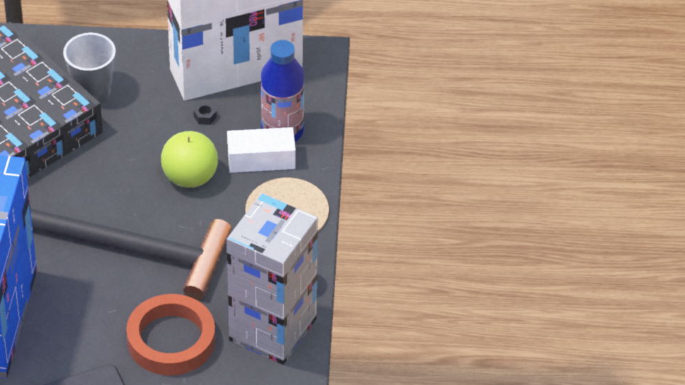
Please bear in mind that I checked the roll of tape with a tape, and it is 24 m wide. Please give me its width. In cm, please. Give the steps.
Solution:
24 m can't be right, so I'll go by the picture.
Depth ≈ 337.6 cm
Endpoints: (127, 334), (214, 334)
Size in the image = 214 − 127 = 87 px
Focal length ≈ 2840 px
Physical size = depth × size in the image ÷ focal length = 337.6 × 87 ÷ 2840 = 10.3 cm
